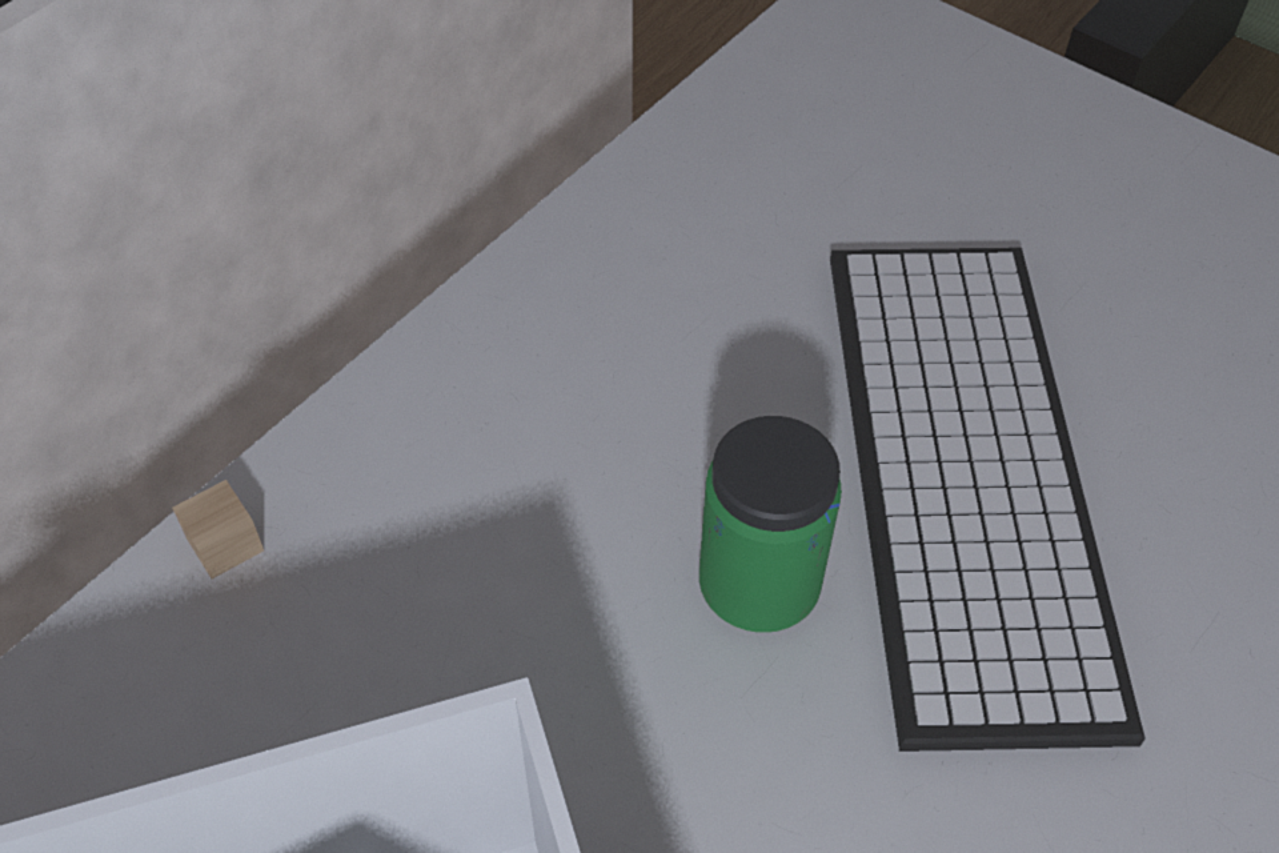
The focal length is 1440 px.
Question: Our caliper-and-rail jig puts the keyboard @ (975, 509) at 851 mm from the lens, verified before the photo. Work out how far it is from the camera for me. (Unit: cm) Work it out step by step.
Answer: Distance = 85.1 cm (from the question)
So the depth is 85.1 cm.
